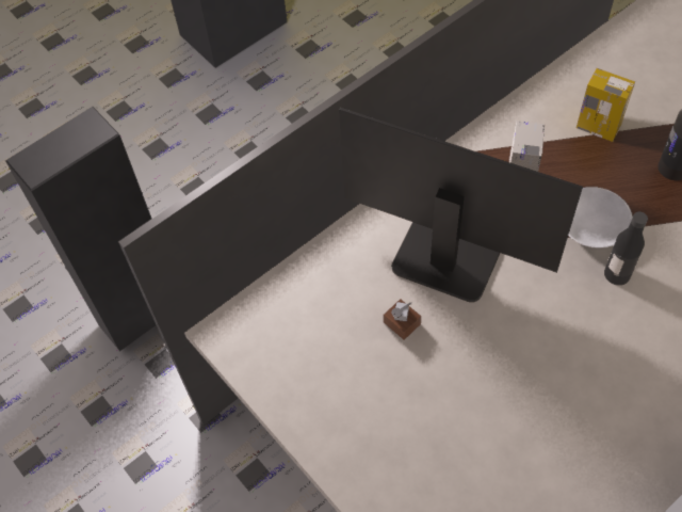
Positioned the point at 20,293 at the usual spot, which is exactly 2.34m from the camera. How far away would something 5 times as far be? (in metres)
11.7m

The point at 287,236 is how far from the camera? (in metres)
1.83m

